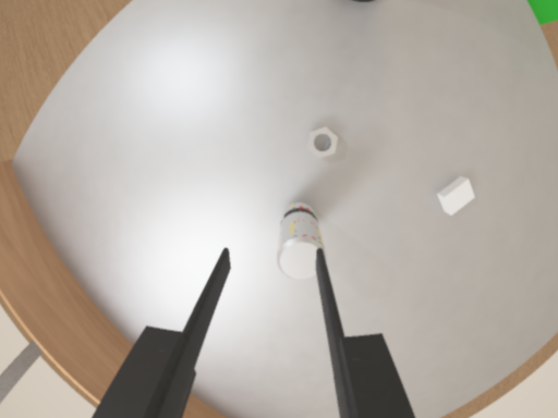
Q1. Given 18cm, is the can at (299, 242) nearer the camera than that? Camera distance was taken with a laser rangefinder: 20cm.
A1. No.

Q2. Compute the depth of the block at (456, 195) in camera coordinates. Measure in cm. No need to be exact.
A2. Roughly 27cm.

